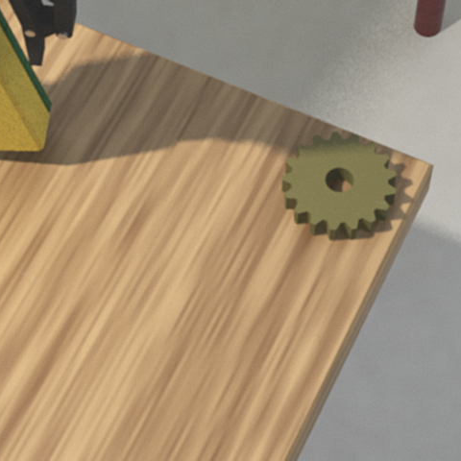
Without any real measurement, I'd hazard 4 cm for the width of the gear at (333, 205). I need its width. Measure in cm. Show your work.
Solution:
Distance from the camera ≈ 86.7 cm
Edge pixels: (283, 182), (395, 190)
Size in pixels = sqrt((395 - 283)^2 + (190 - 182)^2) = 112 px
Focal length ≈ 1680 px
Real size = distance from the camera * size in pixels / focal length = 86.7 * 112 / 1680 = 5.8 cm
